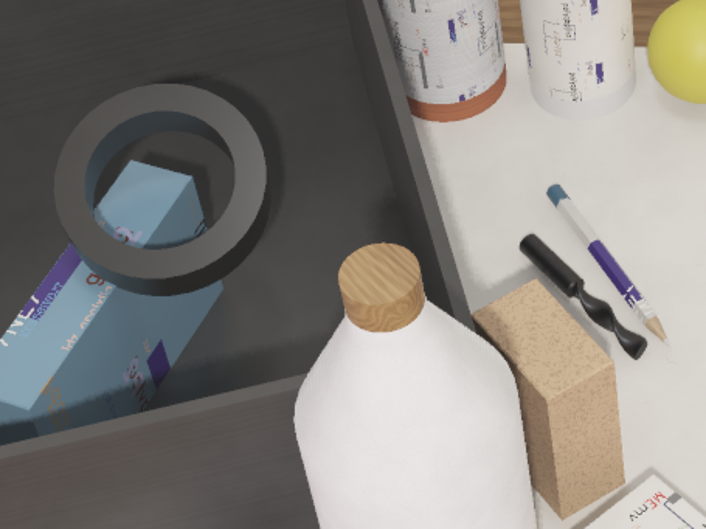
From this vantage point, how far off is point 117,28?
1.335 metres

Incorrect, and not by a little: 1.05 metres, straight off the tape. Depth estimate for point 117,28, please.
1.05 metres

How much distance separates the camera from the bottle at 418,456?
0.673 metres

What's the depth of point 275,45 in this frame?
1.075 metres

